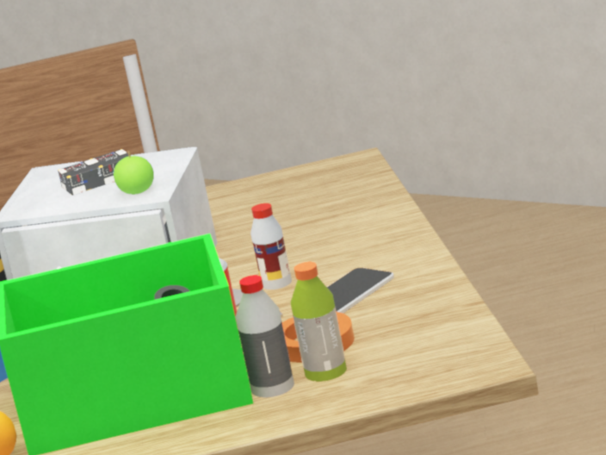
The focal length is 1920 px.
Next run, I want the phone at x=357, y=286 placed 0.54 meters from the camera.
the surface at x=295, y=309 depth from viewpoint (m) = 2.5
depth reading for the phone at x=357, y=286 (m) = 2.78
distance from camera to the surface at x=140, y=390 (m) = 2.47
